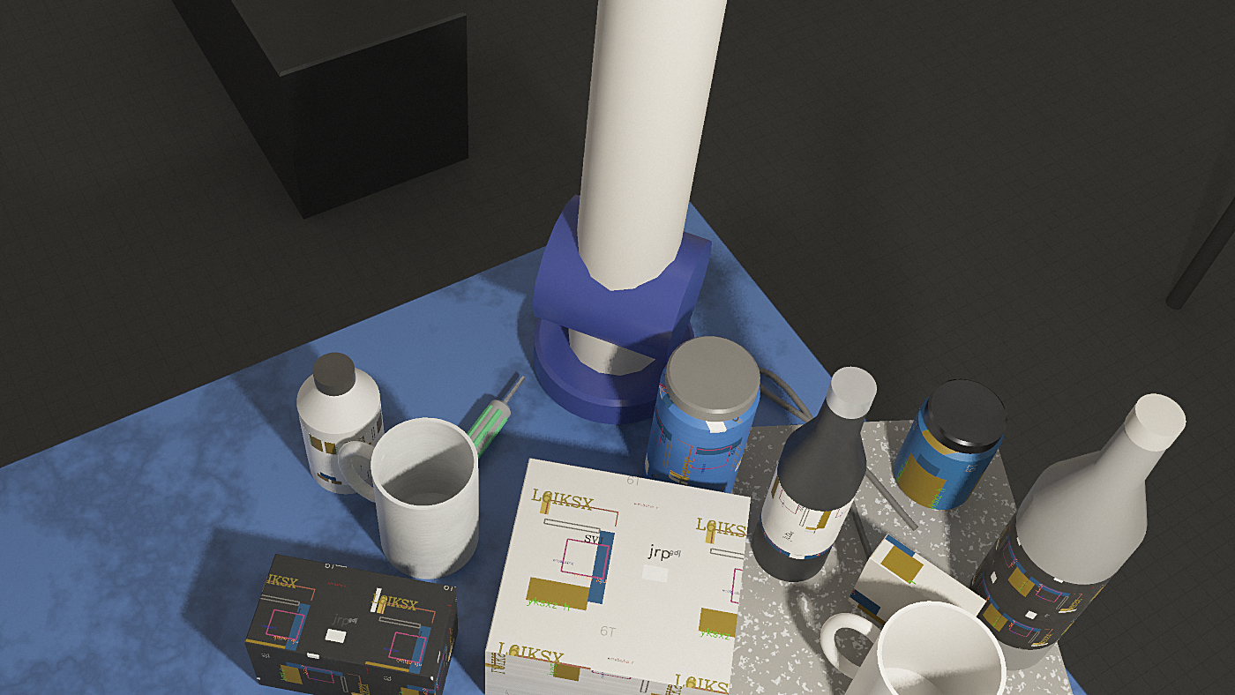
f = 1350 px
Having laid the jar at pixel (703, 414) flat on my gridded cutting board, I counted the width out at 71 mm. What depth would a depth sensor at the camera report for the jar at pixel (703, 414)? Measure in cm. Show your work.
Real span: about 7.1 cm (from the question)
Edge pixels: (656, 402), (752, 420)
Apparent span = sqrt((752 - 656)^2 + (420 - 402)^2) = 98 px
Distance = focal length * real span / apparent span = 1350 * 7.1 / 98 = 97.8 cm
